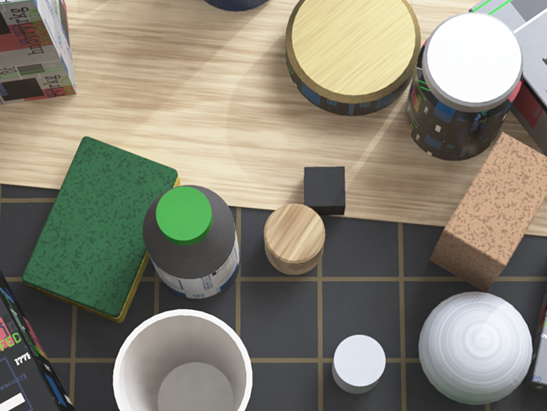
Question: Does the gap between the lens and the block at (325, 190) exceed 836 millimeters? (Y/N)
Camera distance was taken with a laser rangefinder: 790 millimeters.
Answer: N

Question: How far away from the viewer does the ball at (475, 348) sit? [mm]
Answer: 733 millimeters

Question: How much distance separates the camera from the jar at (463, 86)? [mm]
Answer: 721 millimeters

